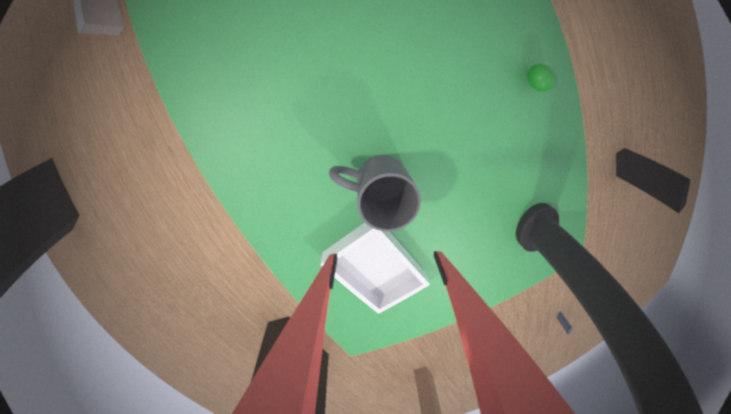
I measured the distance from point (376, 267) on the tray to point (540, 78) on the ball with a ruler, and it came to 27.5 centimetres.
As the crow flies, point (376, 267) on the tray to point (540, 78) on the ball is 27.5 centimetres.
